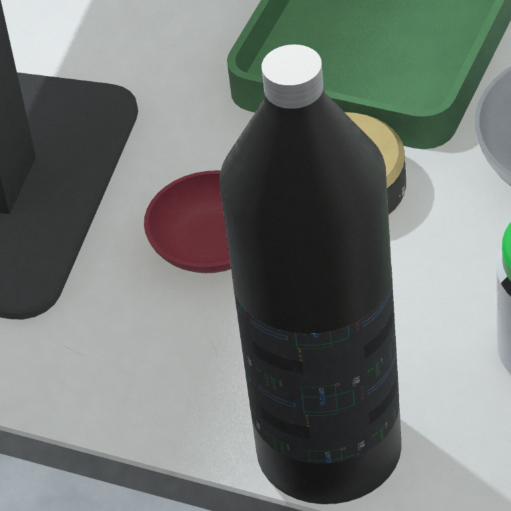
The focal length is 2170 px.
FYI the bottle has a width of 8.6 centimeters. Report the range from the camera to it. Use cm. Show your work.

Actual size: about 8.6 cm (as stated)
Edge pixels: (232, 279), (391, 269)
Size in pixels = sqrt((391 - 232)^2 + (279 - 269)^2) = 159 px
Depth = focal length * actual size / size in pixels = 2170 * 8.6 / 159 = 117.4 cm
